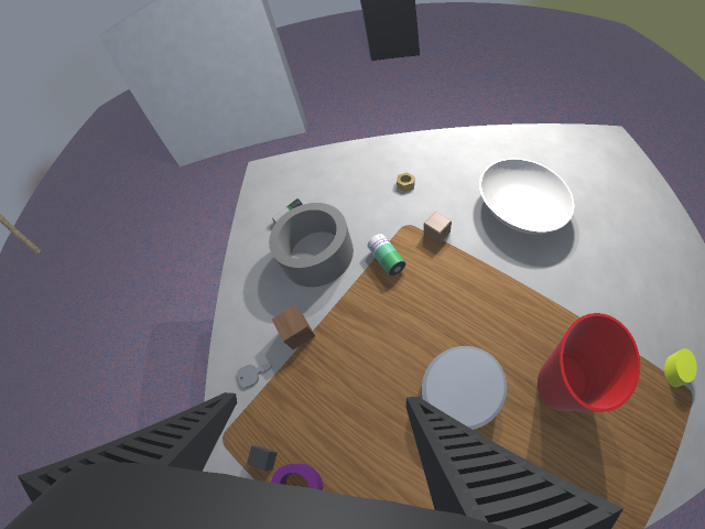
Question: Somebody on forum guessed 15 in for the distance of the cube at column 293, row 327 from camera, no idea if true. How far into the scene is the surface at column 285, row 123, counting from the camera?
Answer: 63 in

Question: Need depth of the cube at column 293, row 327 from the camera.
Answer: 13.4 in

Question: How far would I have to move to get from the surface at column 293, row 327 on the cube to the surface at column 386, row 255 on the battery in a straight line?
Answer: 5.4 in

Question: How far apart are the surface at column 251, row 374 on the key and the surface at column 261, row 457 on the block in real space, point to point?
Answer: 4.1 in

